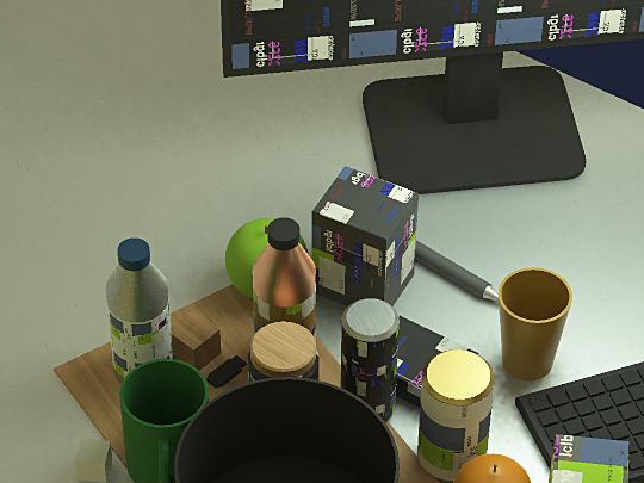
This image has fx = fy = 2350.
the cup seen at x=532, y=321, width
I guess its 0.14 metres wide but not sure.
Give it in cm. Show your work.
Depth: about 222.7 cm
Edge pixels: (500, 324), (564, 324)
Span in the image = 564 - 500 = 64 px
Real span = depth * span in the image / focal length = 222.7 * 64 / 2350 = 6.1 cm
